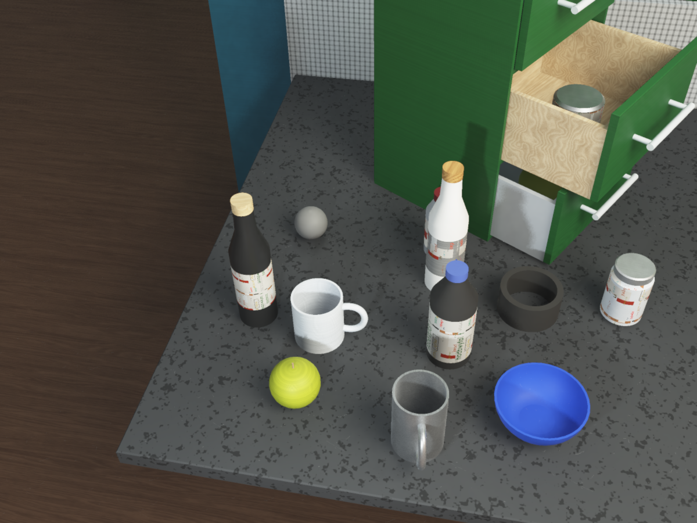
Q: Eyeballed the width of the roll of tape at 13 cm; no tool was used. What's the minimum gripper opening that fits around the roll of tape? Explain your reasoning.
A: Depth: about 114.9 cm
Edge pixels: (499, 292), (560, 305)
Apparent span = sqrt((560 - 499)^2 + (305 - 292)^2) = 62 px
Focal length: about 770 px
Real span = depth * apparent span / focal length = 114.9 * 62 / 770 = 9.3 cm
